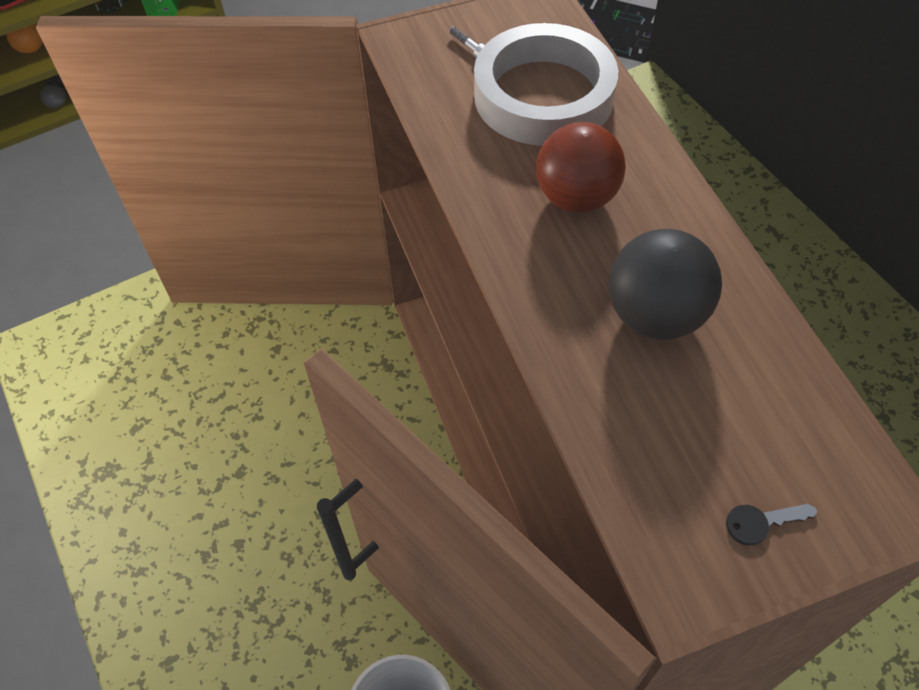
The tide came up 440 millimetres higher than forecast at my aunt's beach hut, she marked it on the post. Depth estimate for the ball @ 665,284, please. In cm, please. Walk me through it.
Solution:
Real size ≈ 6.2 cm
Edge pixels: (625, 323), (705, 243)
Size in pixels = √((705 − 625)² + (323 − 243)²) = 113 px
Focal length ≈ 880 px
Depth = focal length × real size / size in pixels = 880 × 6.2 / 113 = 48.3 cm
